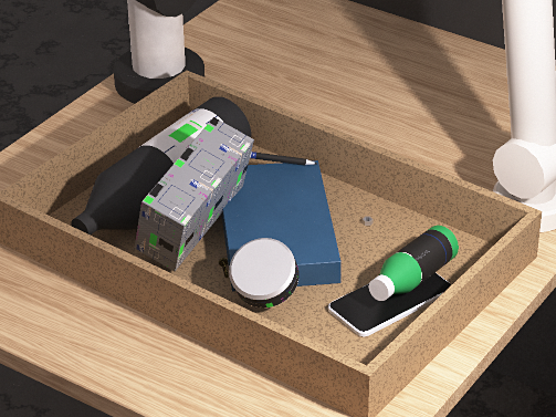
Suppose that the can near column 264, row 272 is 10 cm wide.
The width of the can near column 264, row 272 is 10 cm.
